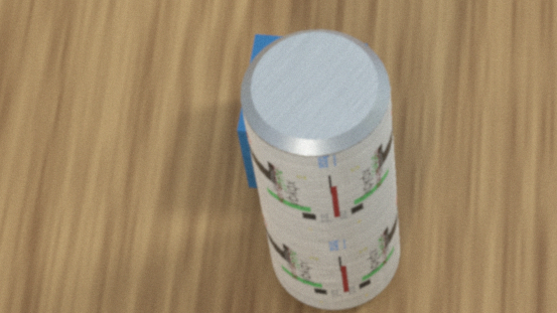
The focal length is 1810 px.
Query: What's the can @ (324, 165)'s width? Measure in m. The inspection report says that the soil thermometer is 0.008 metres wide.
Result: Looks like 0.051 metres.
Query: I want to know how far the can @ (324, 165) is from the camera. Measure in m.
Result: Close to 0.637 metres.
